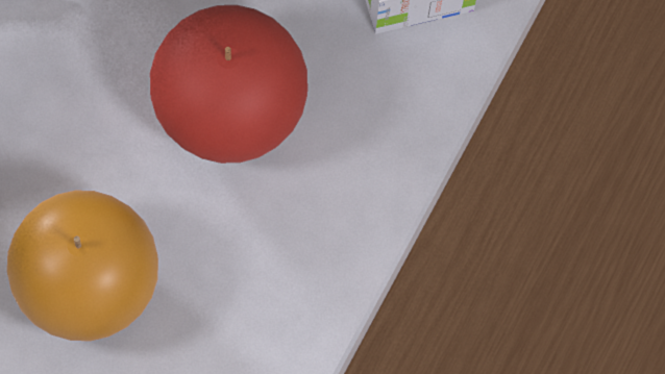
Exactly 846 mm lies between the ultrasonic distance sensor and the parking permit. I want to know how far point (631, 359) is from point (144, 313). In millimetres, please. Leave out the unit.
949

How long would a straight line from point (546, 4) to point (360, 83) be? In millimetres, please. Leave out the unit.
964

